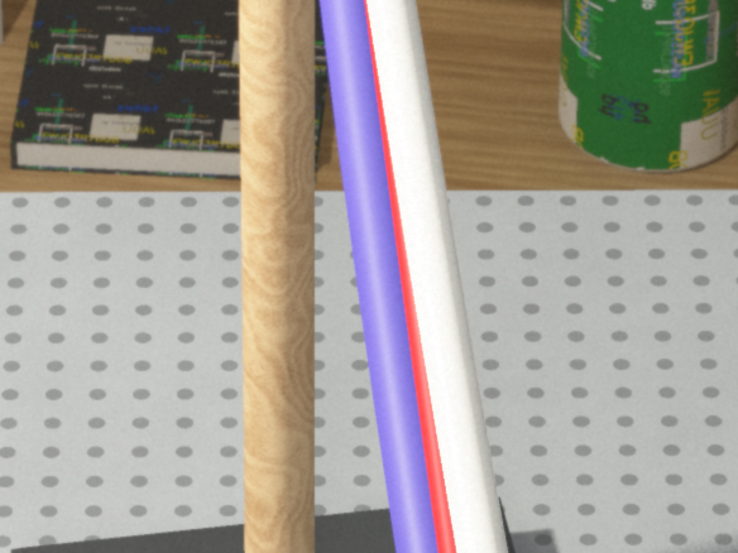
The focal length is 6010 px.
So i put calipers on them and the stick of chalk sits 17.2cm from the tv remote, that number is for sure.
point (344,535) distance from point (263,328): 9.3cm
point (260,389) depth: 121.5cm
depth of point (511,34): 243.3cm
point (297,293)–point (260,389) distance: 2.6cm
